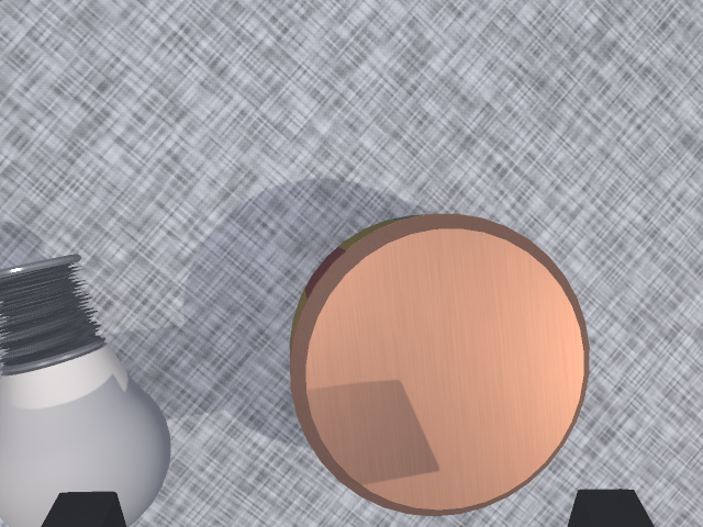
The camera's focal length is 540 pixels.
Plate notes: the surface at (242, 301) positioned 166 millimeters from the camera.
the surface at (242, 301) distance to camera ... 166 millimeters
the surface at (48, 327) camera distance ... 132 millimeters
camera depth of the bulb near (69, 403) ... 128 millimeters
